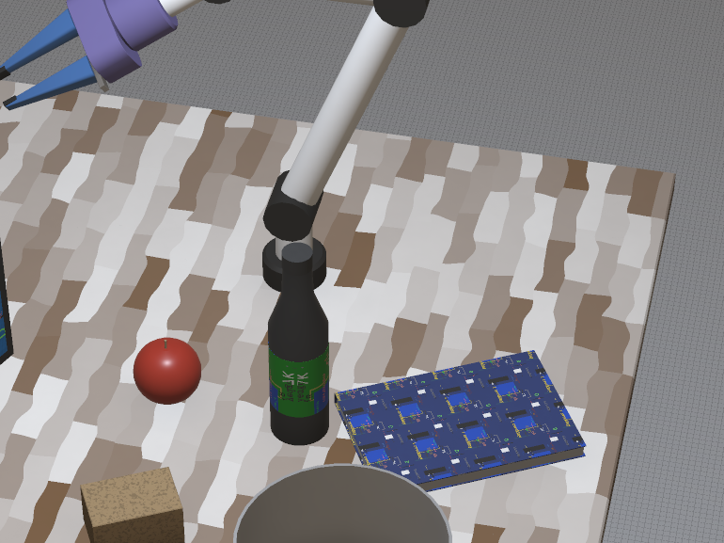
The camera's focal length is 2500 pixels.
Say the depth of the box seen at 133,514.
2.39m

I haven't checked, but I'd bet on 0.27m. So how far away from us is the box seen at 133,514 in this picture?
2.39m

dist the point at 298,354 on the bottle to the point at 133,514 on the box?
0.23m

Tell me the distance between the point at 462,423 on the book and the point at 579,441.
0.12m

